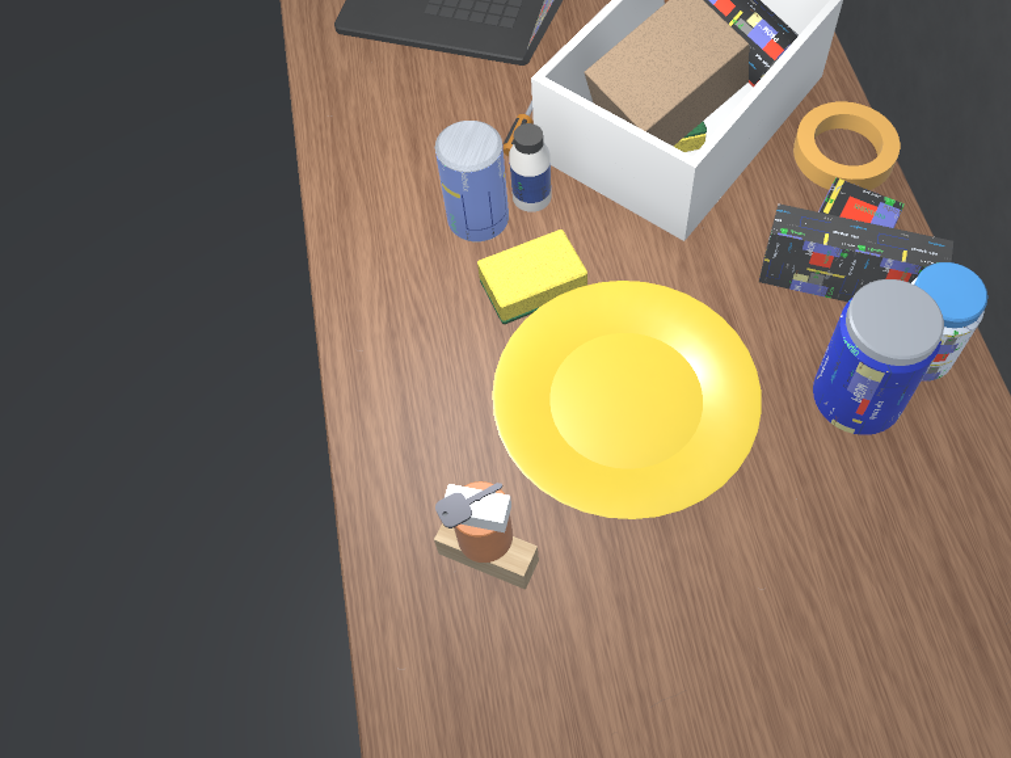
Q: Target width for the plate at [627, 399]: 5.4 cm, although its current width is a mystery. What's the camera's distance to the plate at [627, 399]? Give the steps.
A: True size ≈ 25.6 cm
Edges: (493, 399), (761, 399)
Apparent size = 761 - 493 = 268 px
Focal length ≈ 1040 px
Distance = focal length * true size / apparent size = 1040 * 25.6 / 268 = 99.3 cm
